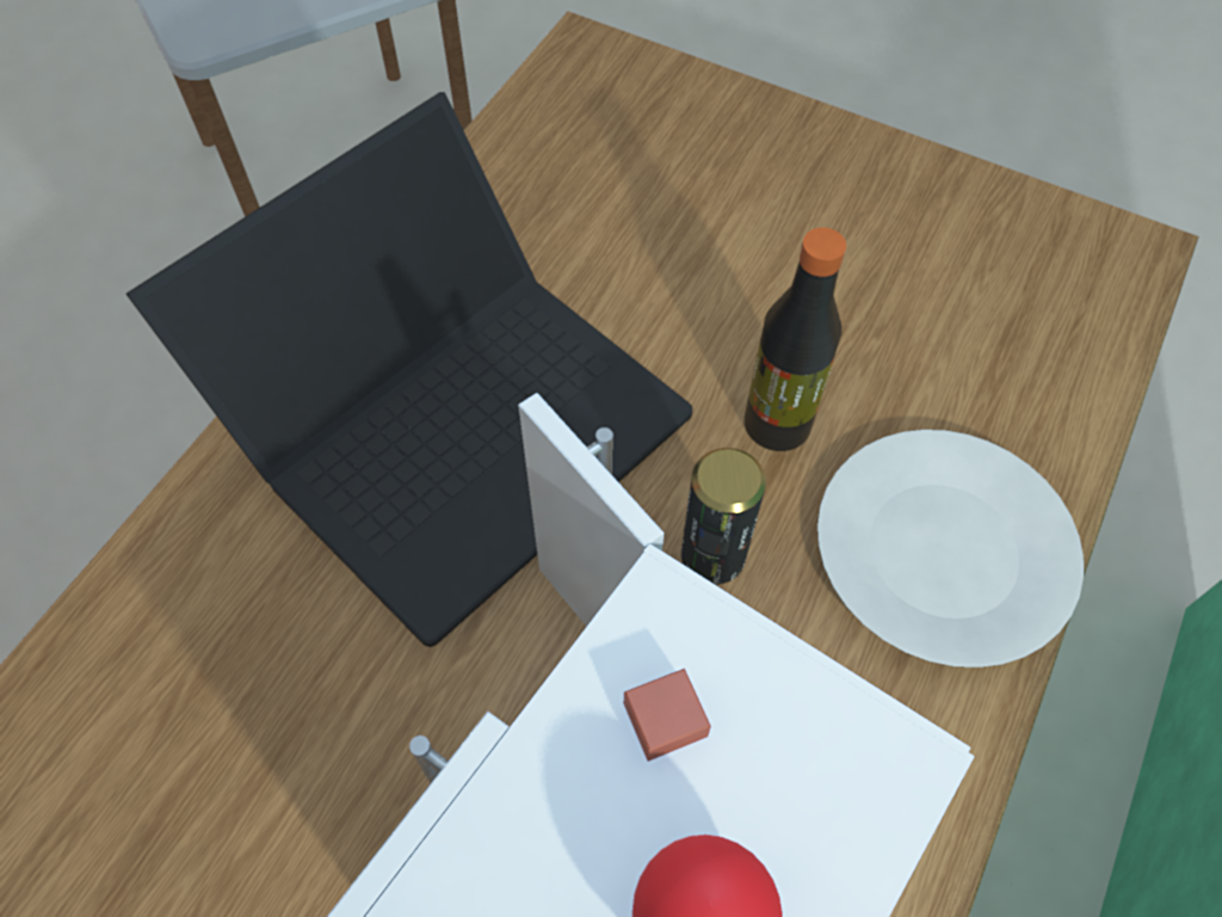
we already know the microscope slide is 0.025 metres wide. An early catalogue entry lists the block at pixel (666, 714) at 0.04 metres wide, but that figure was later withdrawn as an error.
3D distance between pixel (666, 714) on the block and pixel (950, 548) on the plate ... 0.43 metres
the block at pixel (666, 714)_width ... 0.03 metres
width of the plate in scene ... 0.21 metres
